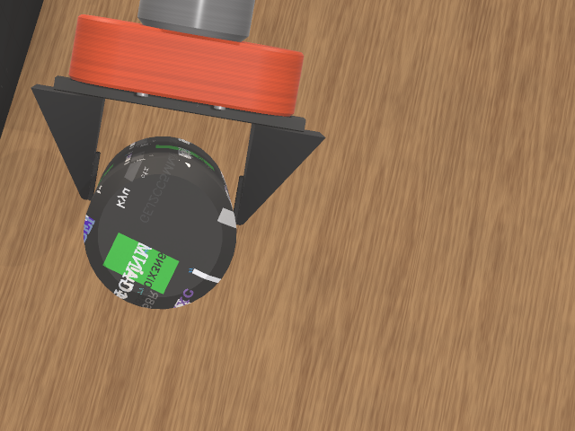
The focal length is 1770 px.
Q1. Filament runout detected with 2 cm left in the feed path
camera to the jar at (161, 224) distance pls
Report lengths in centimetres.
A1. 72

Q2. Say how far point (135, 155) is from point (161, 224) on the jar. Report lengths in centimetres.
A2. 4.7

